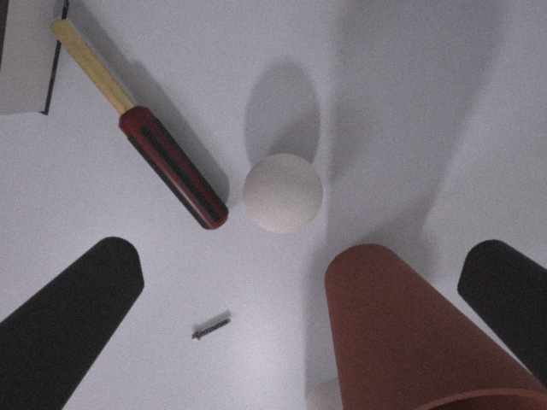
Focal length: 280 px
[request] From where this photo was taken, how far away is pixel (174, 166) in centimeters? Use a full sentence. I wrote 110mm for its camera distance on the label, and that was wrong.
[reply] The camera is separated from pixel (174, 166) by 14.4cm.
